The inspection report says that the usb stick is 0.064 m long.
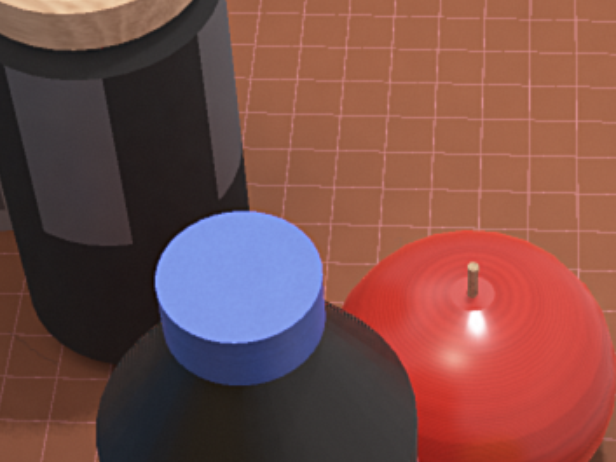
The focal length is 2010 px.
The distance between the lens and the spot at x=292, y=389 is 0.369 m.
